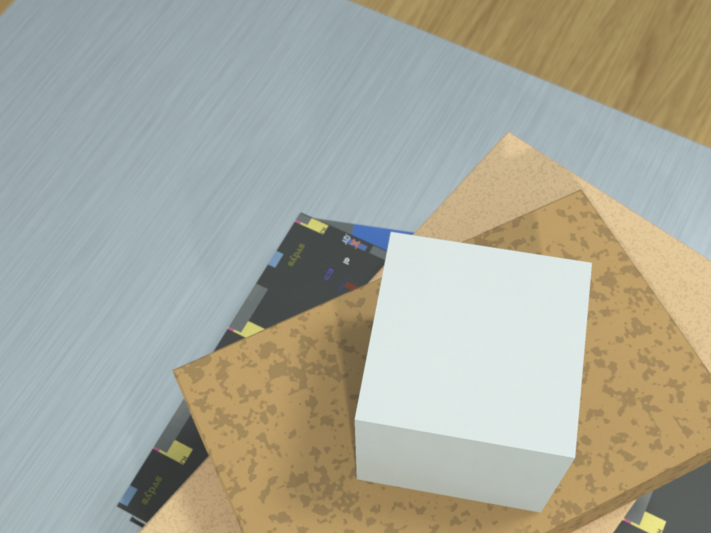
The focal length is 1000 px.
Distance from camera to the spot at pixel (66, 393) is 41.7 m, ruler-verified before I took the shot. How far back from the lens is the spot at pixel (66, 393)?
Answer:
That 41.7 m doesn't fit this picture. I'd estimate 41.7 cm.
